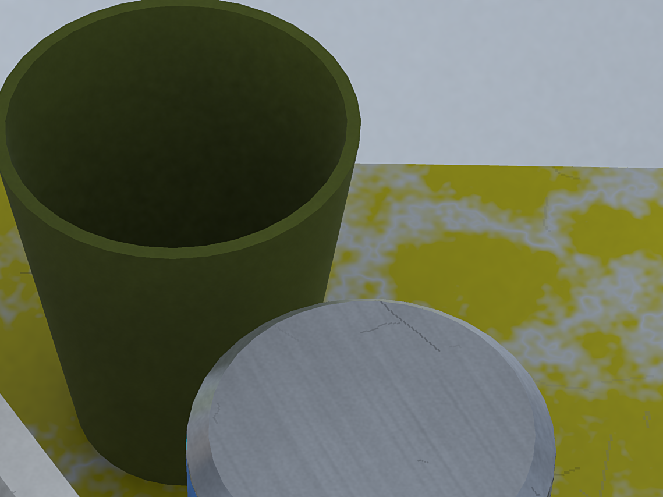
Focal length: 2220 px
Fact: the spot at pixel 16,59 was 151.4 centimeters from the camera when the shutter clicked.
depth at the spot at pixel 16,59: 151.4 centimeters
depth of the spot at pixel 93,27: 50.1 centimeters
